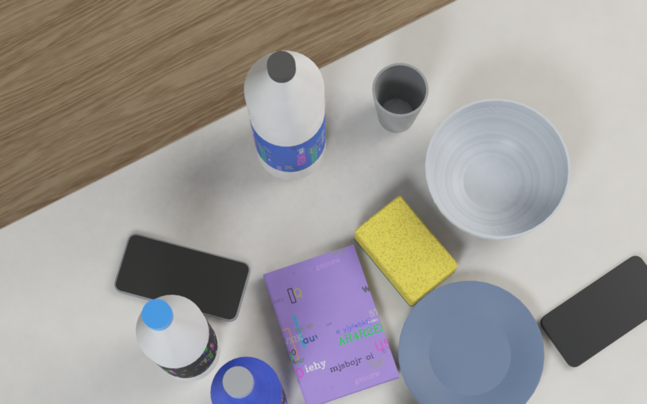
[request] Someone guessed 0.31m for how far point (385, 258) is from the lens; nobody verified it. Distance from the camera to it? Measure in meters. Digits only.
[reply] 1.57
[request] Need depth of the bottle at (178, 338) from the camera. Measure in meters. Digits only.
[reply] 1.37
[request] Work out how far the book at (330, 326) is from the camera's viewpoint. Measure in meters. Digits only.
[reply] 1.58
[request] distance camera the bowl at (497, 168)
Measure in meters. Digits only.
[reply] 1.64
